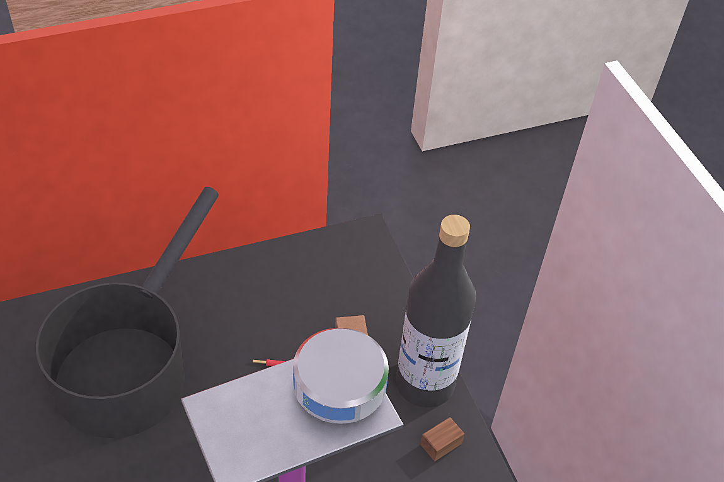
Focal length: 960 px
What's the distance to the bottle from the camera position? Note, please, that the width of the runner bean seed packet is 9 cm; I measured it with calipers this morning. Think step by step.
Actual size ~ 7.3 cm
Edges: (406, 305), (471, 315)
Size in the image = sqrt((471 - 406)**2 + (315 - 305)**2) = 66 px
Depth = focal length * actual size / size in the image = 960 * 7.3 / 66 = 106.2 cm
